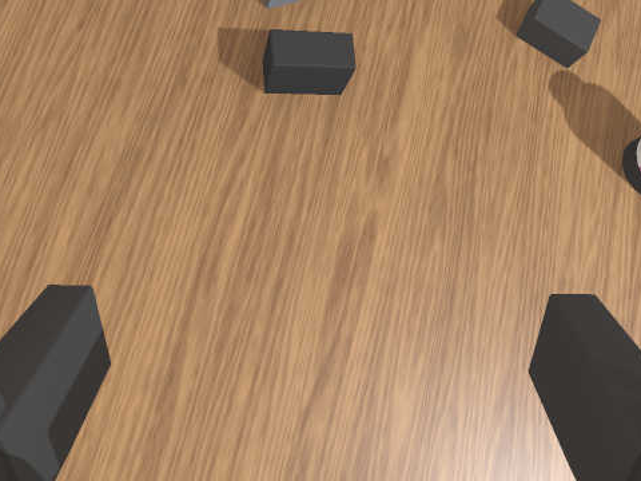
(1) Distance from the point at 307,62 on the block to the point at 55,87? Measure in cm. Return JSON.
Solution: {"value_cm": 16.1}
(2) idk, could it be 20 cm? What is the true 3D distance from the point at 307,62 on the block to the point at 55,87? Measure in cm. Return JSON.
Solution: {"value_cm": 16.1}
